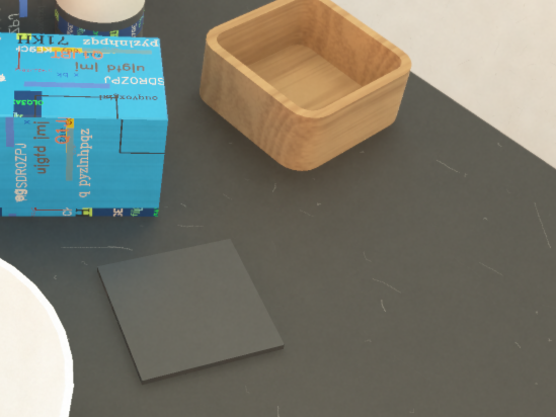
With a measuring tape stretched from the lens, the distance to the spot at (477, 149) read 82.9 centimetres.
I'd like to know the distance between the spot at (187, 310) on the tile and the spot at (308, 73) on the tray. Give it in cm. 26.8 cm
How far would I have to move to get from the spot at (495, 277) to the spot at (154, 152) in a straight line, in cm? 24.9 cm
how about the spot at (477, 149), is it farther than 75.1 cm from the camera yes
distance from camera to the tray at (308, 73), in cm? 85.8 cm
